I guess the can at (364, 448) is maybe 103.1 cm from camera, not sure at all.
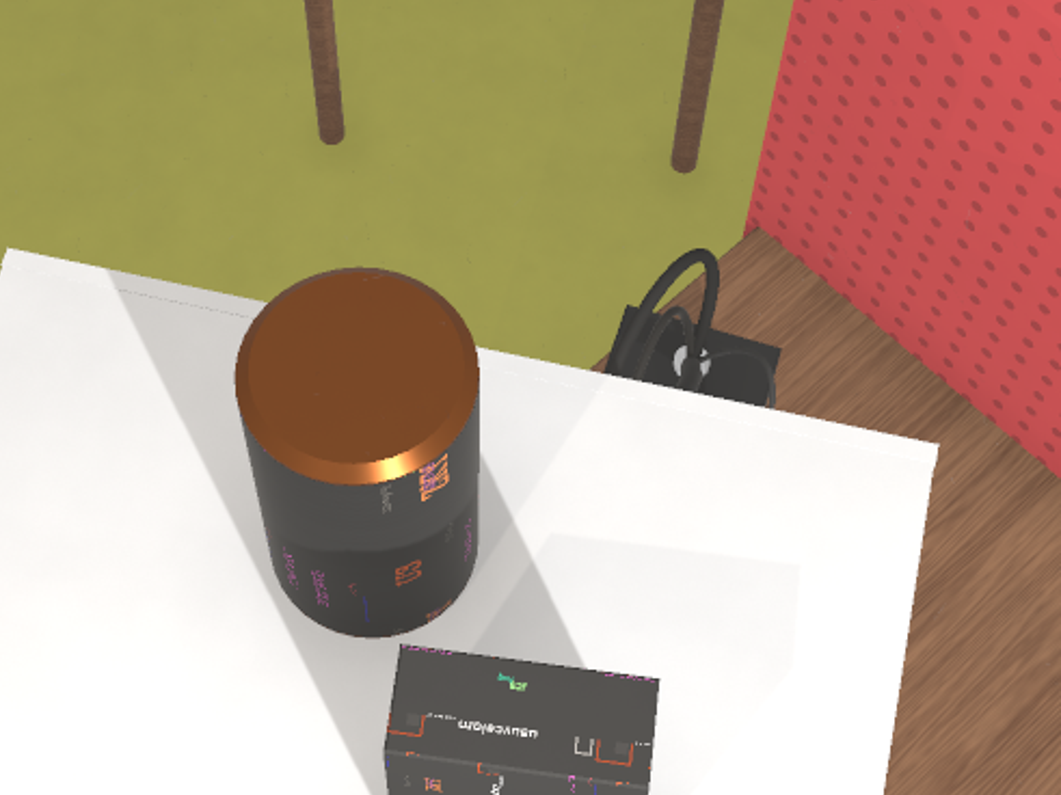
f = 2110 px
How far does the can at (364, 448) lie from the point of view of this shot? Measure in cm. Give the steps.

Real size ≈ 6.4 cm
Endpoints: (249, 453), (478, 453)
Size in the image = 478 − 249 = 229 px
Distance from the camera = focal length × real size / size in the image = 2110 × 6.4 / 229 = 59.0 cm
